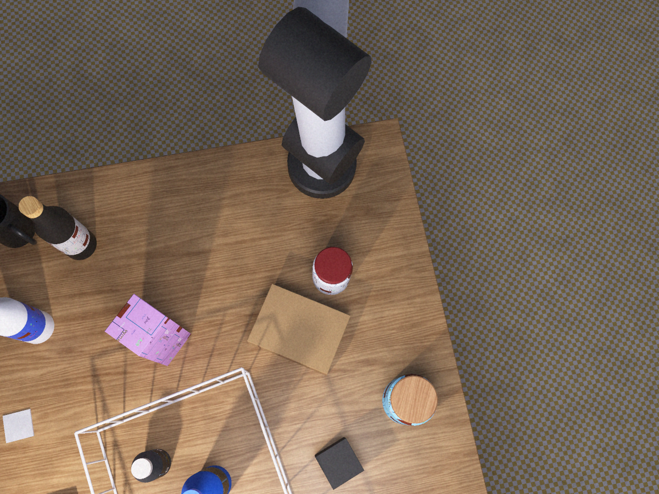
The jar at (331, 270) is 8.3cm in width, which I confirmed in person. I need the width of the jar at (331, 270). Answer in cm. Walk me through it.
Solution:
Real span: about 8.3 cm (as stated)
There's nothing to calculate: the width is 8.3 cm.
